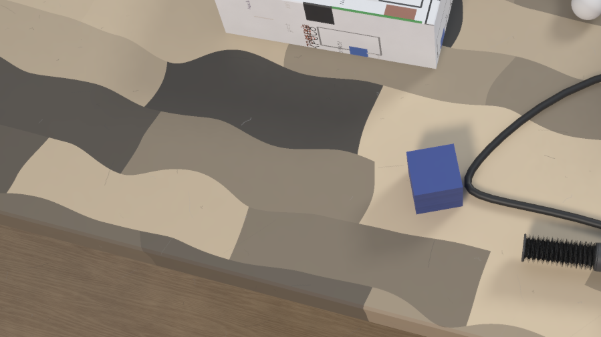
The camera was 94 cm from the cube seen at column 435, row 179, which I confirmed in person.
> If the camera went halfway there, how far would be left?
47 cm
